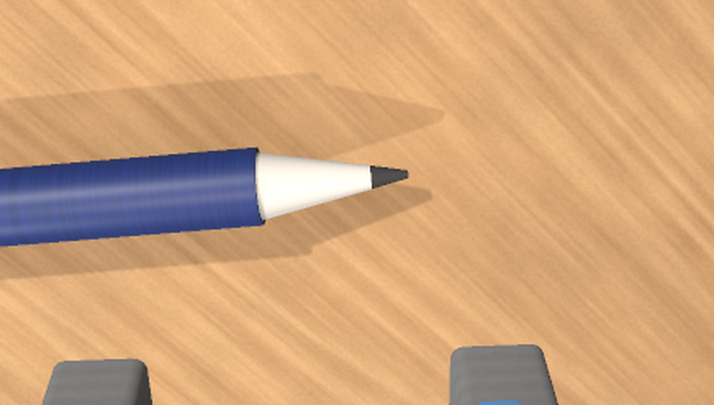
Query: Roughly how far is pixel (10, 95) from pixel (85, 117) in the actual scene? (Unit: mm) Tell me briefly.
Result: Roughly 17 mm.
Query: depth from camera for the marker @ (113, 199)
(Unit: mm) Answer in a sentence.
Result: It's 246 mm away.
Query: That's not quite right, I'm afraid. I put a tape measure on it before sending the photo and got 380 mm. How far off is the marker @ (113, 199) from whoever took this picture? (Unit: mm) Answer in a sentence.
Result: The depth is 380 mm.
